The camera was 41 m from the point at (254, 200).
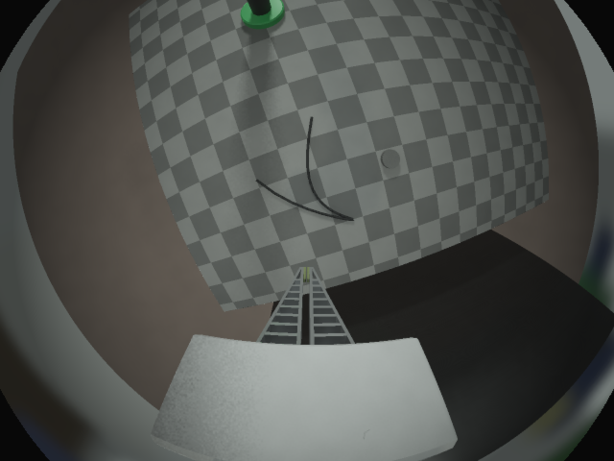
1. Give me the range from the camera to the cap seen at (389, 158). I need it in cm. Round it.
37 cm
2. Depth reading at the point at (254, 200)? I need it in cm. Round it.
41 m can't be right. It looks like about 41 cm.
